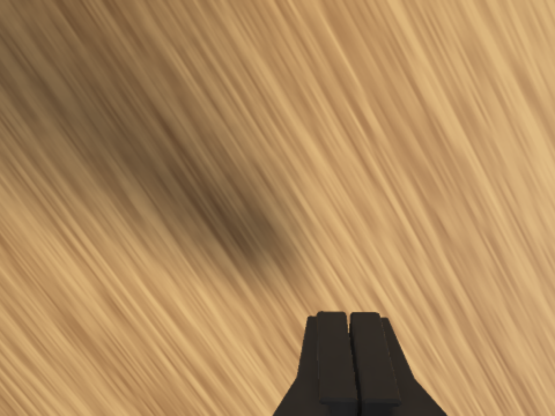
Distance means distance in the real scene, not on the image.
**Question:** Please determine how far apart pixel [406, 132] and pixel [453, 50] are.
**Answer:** 0.9 inches

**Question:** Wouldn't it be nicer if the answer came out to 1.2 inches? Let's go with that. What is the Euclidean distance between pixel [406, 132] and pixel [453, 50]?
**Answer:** 0.9 inches

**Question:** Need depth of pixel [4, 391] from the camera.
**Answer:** 6.9 inches

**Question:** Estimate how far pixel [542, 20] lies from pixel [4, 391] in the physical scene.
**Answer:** 7.4 inches

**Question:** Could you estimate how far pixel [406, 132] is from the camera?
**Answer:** 5.4 inches

